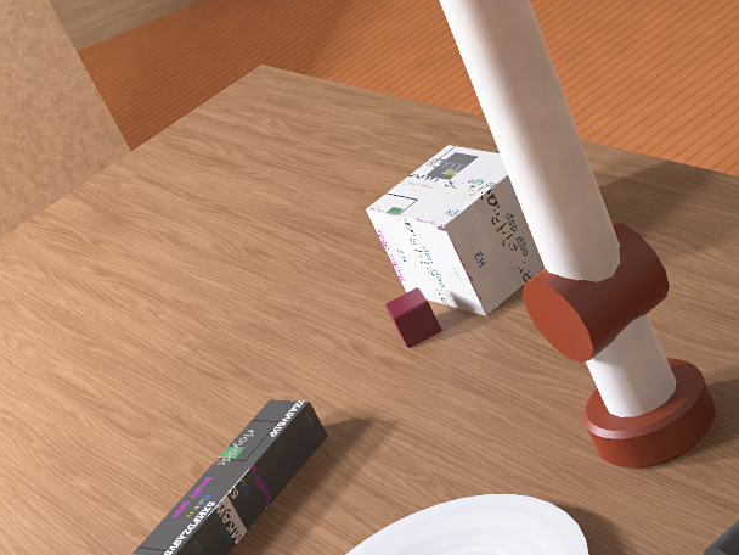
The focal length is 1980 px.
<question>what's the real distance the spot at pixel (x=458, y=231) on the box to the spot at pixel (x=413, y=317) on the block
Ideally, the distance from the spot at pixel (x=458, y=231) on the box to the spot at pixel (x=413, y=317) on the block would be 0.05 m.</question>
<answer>~0.09 m</answer>
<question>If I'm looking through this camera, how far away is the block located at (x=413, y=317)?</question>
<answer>~1.72 m</answer>
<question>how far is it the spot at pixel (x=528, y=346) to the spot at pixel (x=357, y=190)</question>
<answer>~0.46 m</answer>
